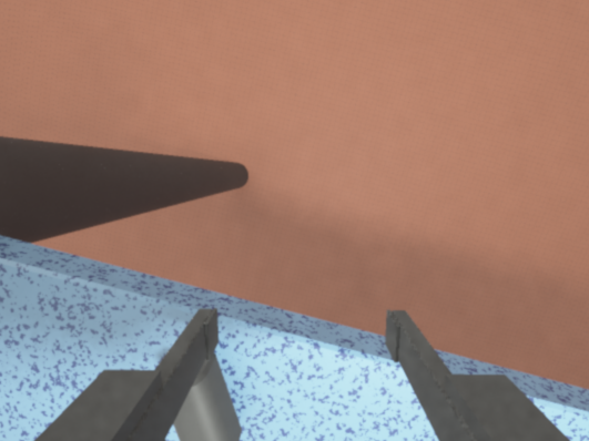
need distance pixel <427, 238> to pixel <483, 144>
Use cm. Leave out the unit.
35.8

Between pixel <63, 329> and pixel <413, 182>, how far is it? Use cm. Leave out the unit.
107

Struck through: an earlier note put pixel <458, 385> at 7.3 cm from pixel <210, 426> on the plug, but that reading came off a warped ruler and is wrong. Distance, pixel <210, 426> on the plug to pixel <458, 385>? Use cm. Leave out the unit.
11.1

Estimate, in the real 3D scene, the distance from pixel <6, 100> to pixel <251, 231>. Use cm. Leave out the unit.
95.7

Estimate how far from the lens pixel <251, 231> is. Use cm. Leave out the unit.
113

